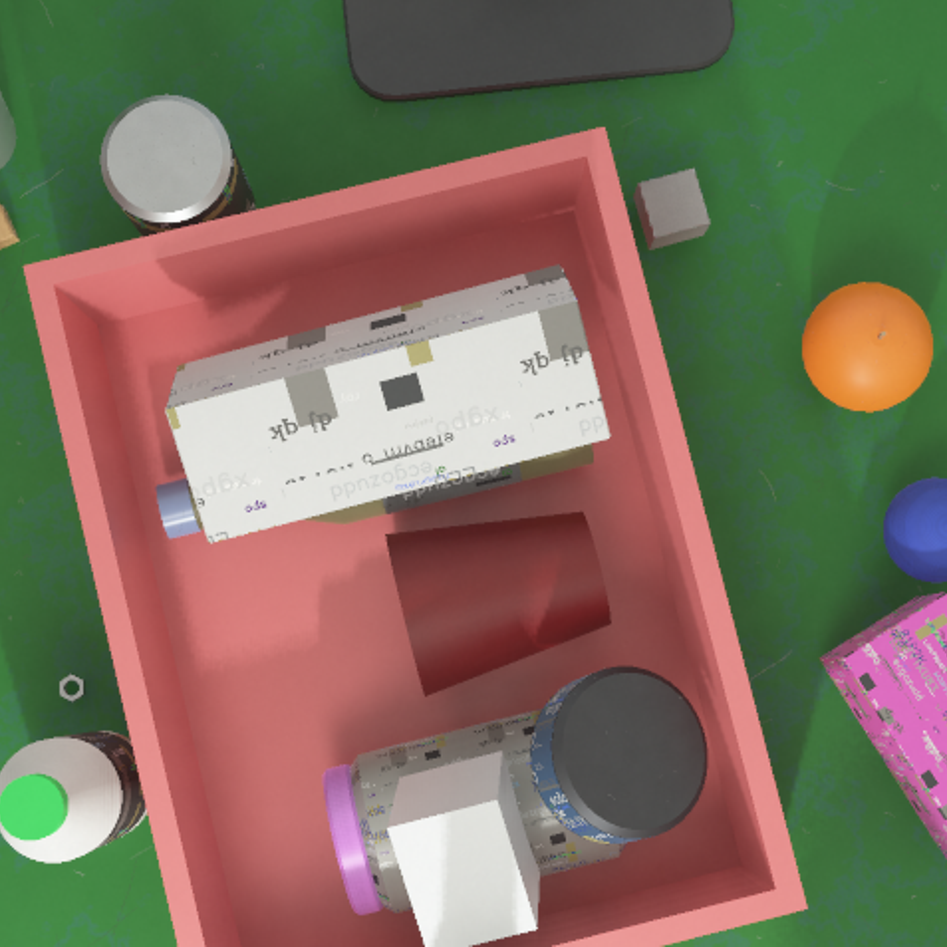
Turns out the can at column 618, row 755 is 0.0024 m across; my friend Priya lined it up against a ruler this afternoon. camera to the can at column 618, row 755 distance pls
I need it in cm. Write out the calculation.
0.0024 m can't be right, so I'll go by the picture.
Physical span ≈ 8.7 cm
Edges: (537, 783), (701, 728)
Span in the image = √((701 − 537)² + (783 − 728)²) = 173 px
Focal length ≈ 1950 px
Distance = focal length × physical span / span in the image = 1950 × 8.7 / 173 = 98.1 cm
